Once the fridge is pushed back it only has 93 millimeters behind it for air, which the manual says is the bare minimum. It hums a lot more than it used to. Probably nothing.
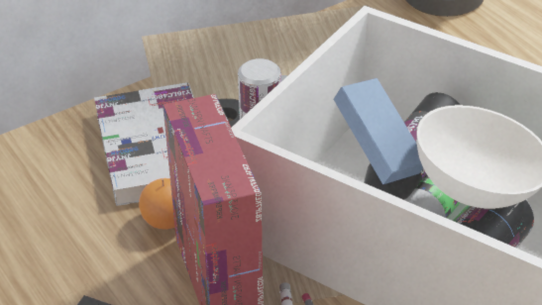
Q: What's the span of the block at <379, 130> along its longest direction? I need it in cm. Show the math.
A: Distance from the camera ≈ 120.9 cm
Opposite edges: (353, 84), (407, 176)
Apparent size = √((407 - 353)² + (176 - 84)²) = 107 px
Focal length ≈ 1060 px
True size = distance from the camera × apparent size / focal length = 120.9 × 107 / 1060 = 12.2 cm
